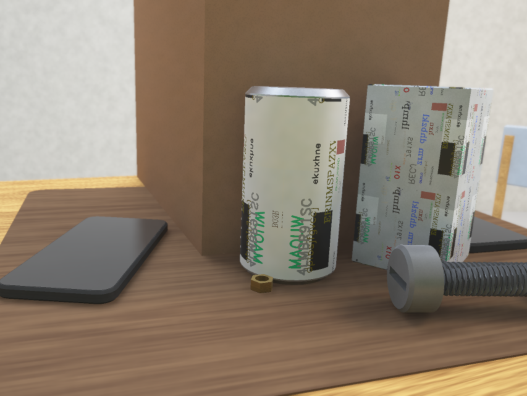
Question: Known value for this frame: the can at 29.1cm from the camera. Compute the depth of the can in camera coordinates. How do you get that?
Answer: Depth = 29.1 cm (given)
No estimate is needed, so the answer is 29.1 cm.
